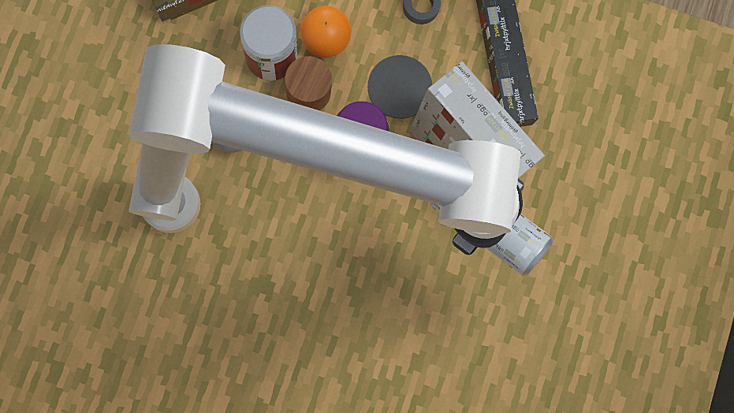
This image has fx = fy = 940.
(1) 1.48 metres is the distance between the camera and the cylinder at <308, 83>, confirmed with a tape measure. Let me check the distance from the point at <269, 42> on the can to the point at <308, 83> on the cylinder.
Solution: Roughly 0.09 metres
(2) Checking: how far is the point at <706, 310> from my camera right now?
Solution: Roughly 1.54 metres
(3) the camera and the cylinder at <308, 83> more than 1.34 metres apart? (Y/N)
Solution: Y
